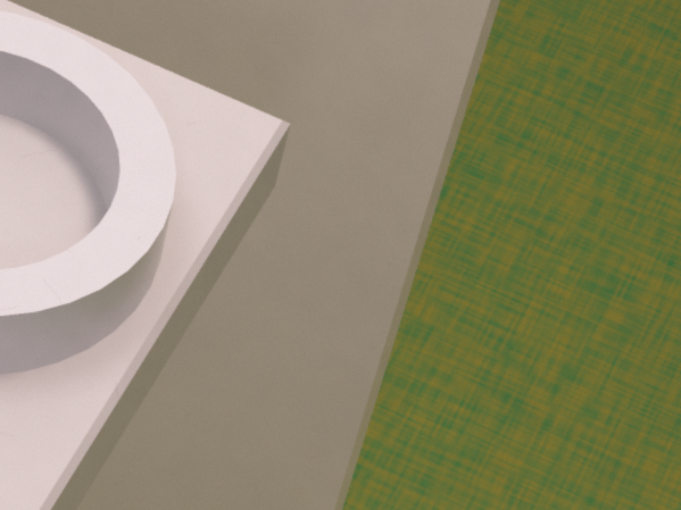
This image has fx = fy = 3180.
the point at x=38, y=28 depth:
84 cm
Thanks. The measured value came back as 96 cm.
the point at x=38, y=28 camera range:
96 cm
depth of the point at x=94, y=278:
90.1 cm
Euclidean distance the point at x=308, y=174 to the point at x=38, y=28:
40.6 cm
